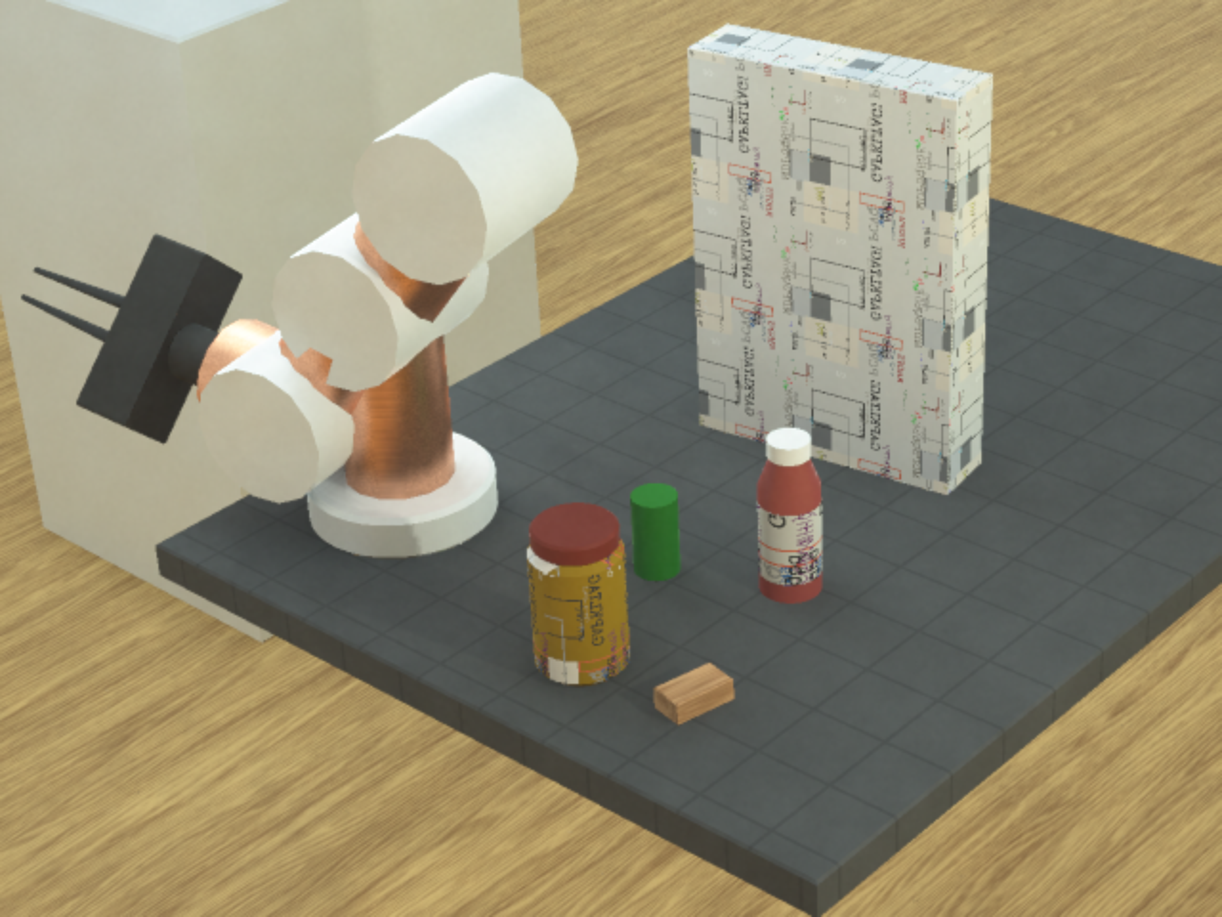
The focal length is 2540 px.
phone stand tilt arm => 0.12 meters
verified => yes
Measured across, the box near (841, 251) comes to 0.23 meters.
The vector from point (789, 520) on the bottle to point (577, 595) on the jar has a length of 0.17 meters.
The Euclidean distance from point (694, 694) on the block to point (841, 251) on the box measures 0.38 meters.
